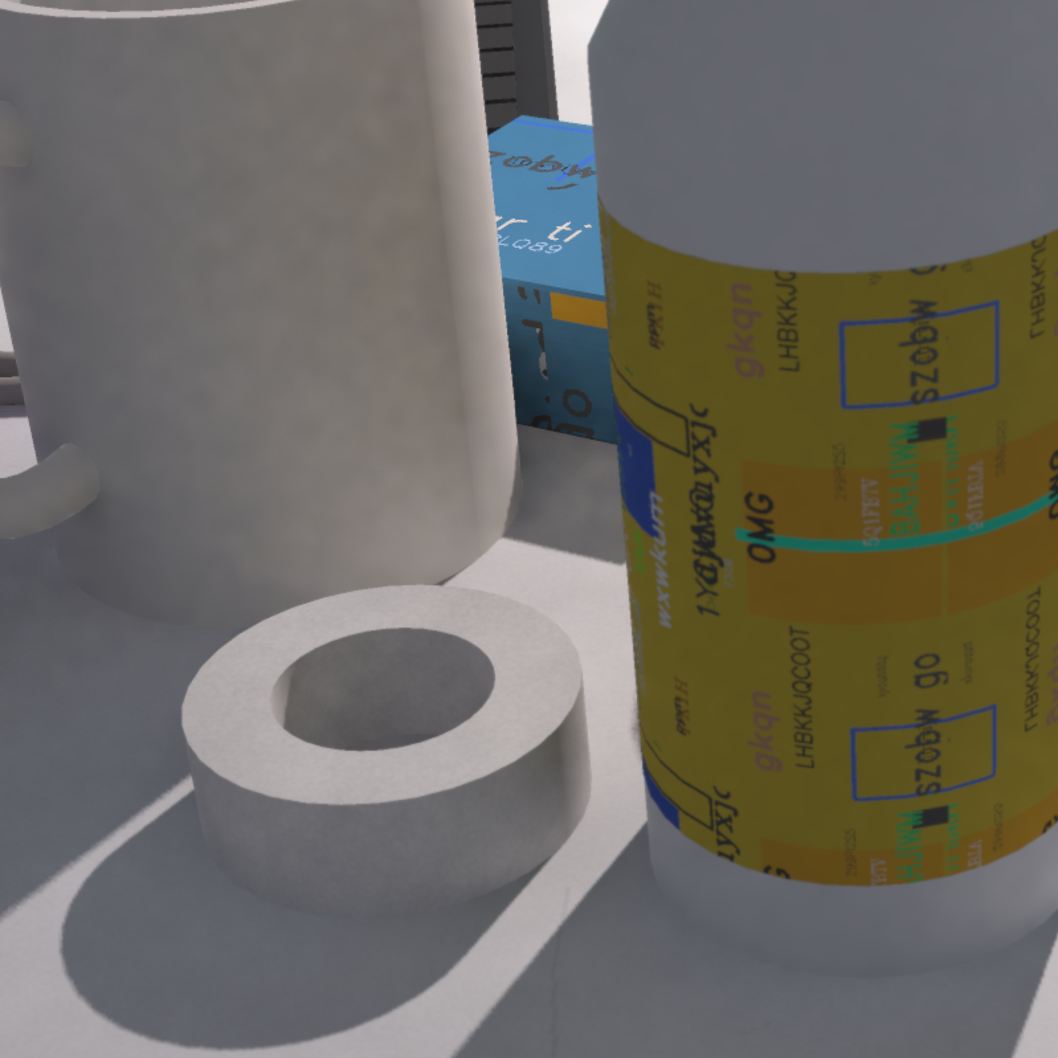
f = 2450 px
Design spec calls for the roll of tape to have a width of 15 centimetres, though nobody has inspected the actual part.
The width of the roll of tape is 5 centimetres.
